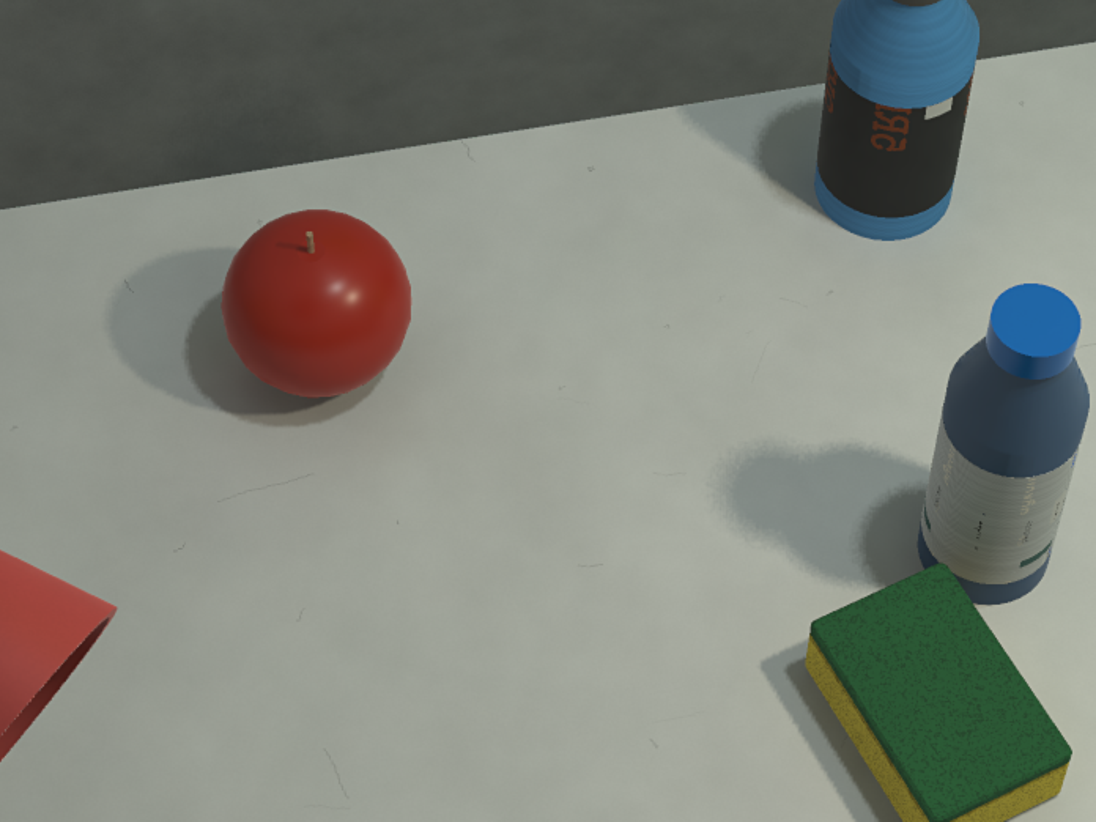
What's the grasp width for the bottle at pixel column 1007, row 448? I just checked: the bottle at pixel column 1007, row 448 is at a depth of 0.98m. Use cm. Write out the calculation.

Depth ≈ 98.0 cm (given)
Edge pixels: (938, 426), (1074, 460)
Size in pixels = √((1074 - 938)² + (460 - 426)²) = 140 px
Focal length ≈ 2850 px
Actual size = depth × size in pixels / focal length = 98.0 × 140 / 2850 = 4.8 cm
